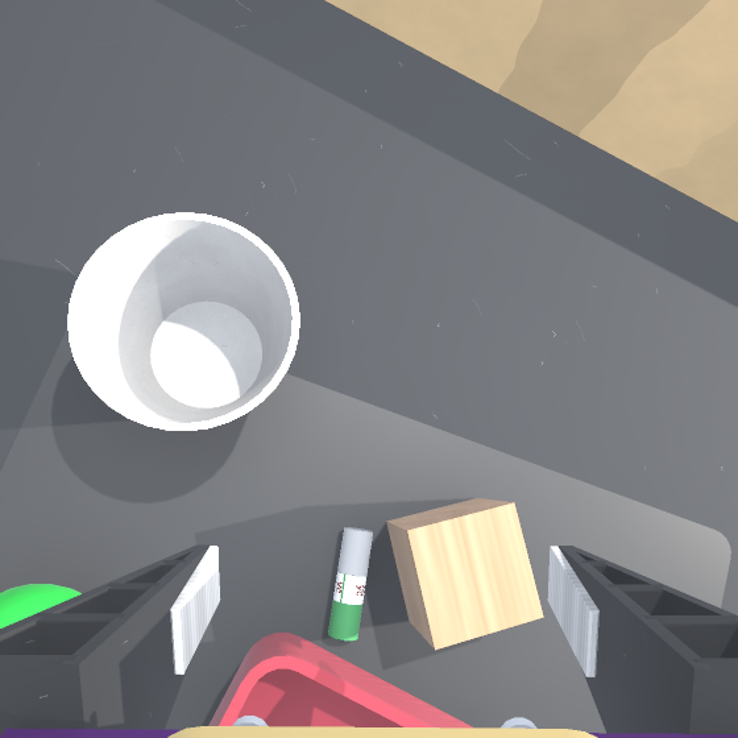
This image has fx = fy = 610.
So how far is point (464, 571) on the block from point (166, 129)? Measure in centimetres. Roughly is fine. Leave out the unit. 27
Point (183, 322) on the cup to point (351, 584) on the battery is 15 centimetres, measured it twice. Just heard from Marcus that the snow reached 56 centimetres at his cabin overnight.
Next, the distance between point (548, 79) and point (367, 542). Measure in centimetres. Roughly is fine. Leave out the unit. 43
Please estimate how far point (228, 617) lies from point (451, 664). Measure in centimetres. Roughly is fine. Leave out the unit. 11
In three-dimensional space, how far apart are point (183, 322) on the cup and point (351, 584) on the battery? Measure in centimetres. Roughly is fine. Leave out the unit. 15
